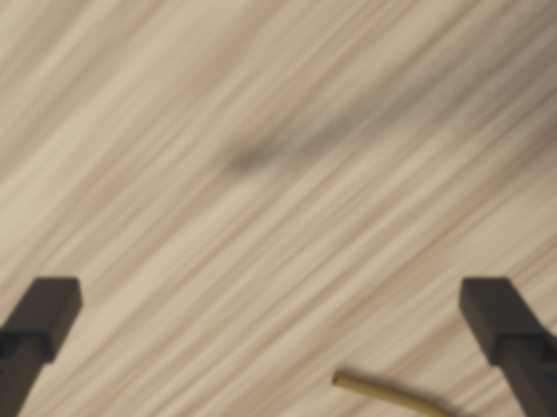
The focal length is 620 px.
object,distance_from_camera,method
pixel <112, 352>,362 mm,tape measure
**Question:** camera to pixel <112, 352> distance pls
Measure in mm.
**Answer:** 362 mm

